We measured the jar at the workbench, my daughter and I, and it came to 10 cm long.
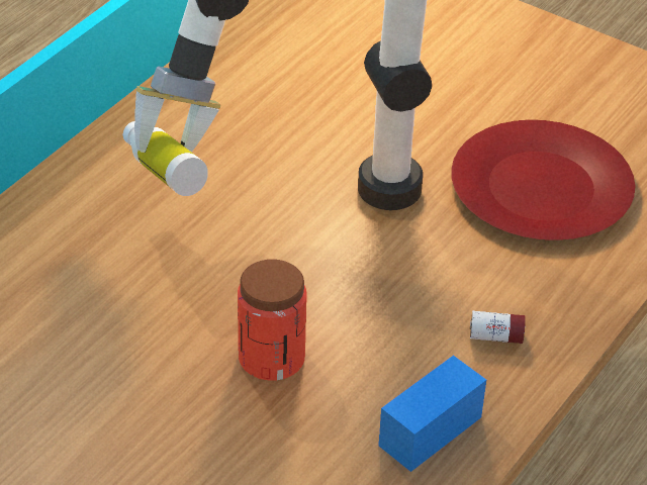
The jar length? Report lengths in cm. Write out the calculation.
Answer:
Physical size = 10.0 cm, as given
There's nothing to calculate: the length is 10.0 cm.
